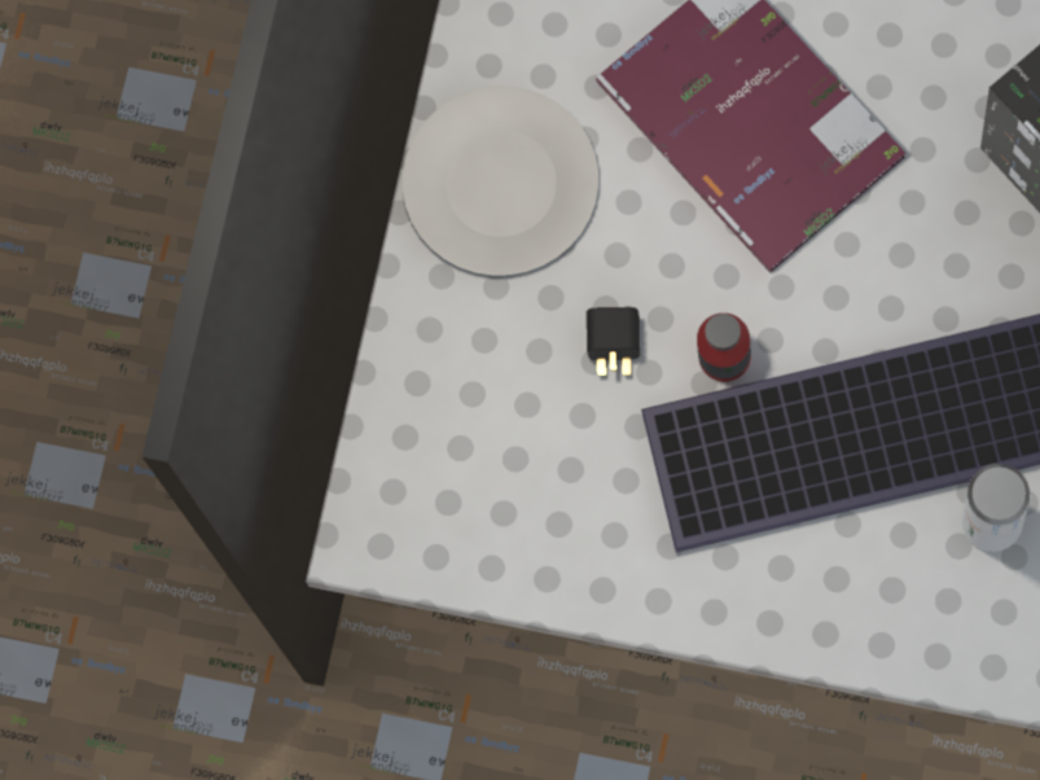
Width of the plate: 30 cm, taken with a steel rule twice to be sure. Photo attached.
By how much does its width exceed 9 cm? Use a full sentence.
That would be 21 cm.
